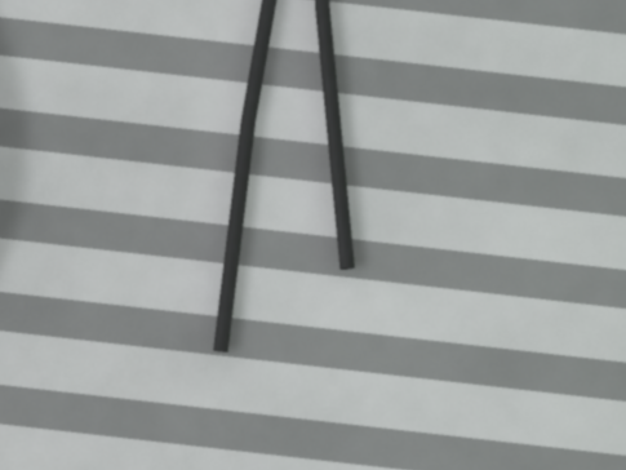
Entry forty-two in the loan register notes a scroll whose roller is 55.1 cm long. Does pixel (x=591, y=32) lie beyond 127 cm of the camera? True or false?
false

